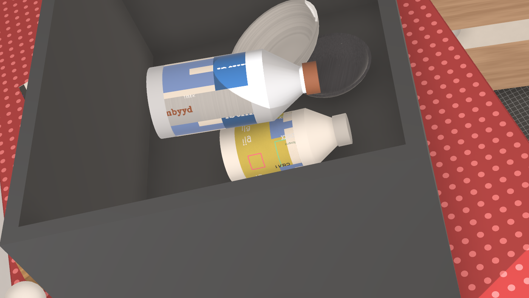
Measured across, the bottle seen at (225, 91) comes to 0.067m.
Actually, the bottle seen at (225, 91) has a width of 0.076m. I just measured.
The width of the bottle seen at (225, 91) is 0.076m.
